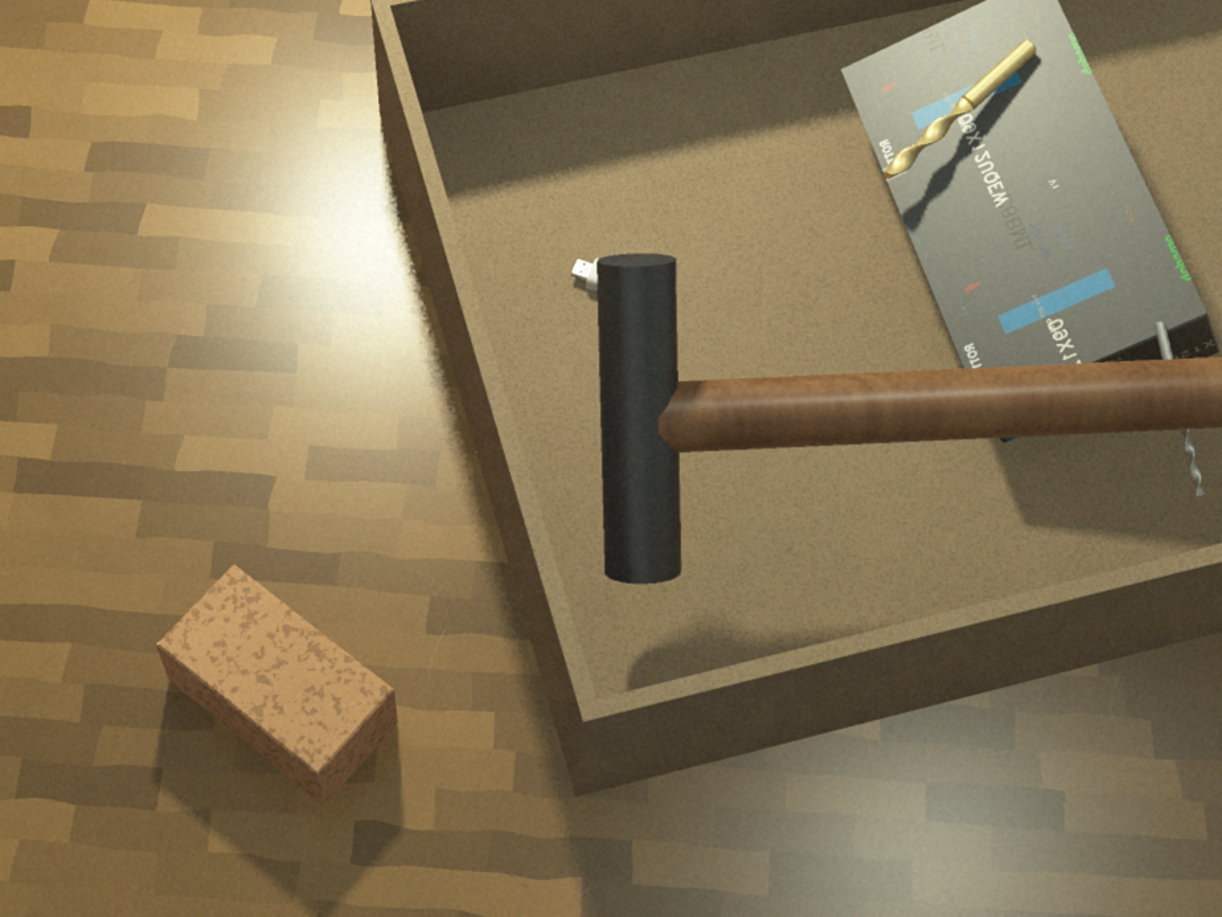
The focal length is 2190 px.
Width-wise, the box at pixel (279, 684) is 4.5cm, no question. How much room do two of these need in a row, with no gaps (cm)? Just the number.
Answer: 9
